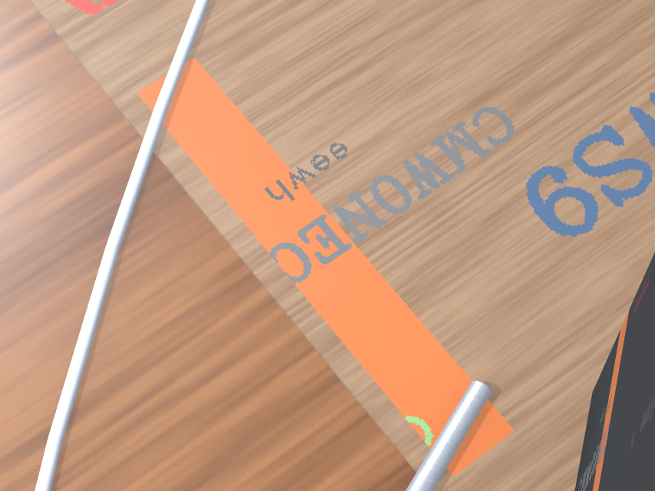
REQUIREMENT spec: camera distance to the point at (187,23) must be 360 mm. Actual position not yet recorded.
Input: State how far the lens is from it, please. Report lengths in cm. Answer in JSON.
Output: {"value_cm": 41}
